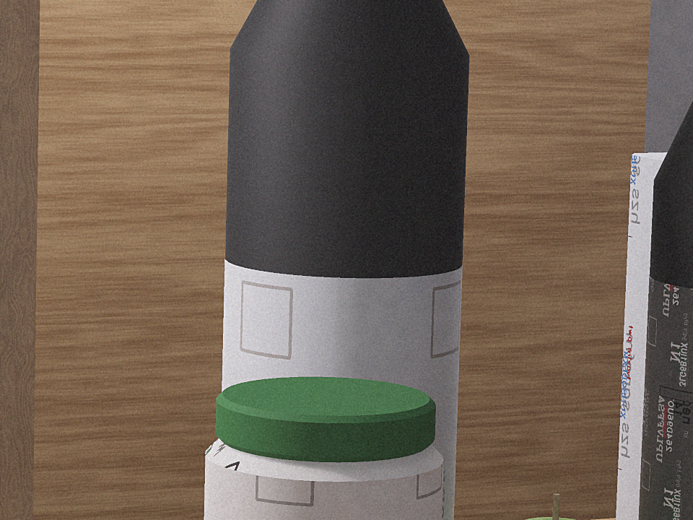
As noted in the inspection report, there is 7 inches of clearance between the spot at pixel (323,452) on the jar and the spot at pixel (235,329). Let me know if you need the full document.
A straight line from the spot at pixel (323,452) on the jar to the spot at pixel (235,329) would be 7 inches long.
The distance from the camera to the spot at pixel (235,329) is 48.2 inches.
